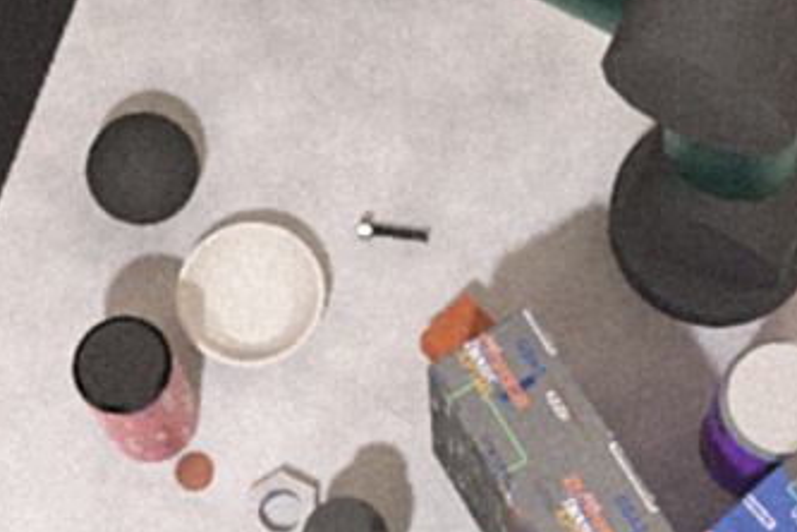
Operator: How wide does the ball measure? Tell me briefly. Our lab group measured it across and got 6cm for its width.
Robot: 6cm
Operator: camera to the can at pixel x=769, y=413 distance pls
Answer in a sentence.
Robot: The depth is 111.5cm.
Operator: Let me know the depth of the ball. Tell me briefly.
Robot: 122.6cm from the camera.
